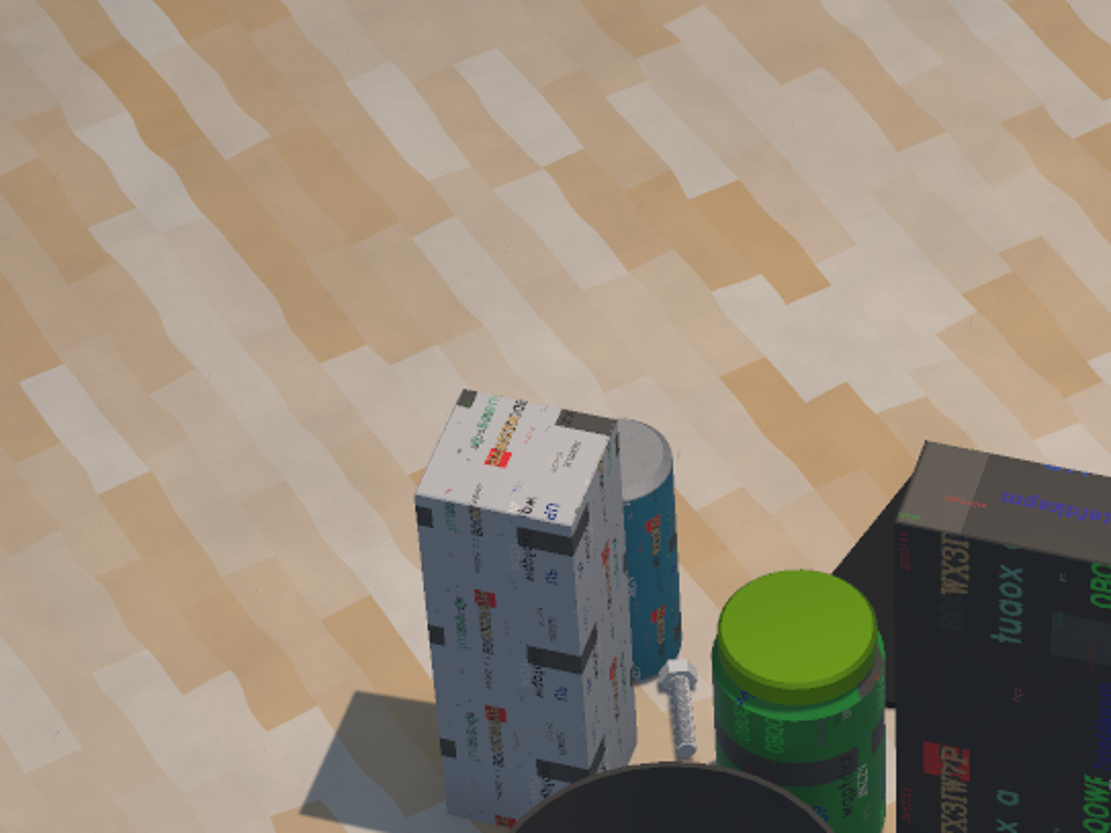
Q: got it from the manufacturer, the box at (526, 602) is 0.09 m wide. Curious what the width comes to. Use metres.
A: 0.09 m
